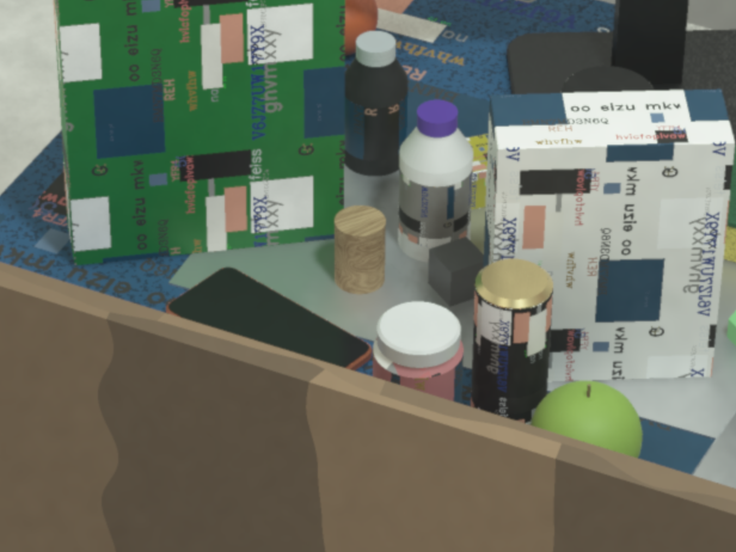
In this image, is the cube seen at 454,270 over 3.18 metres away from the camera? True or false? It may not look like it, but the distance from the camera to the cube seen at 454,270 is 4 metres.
true
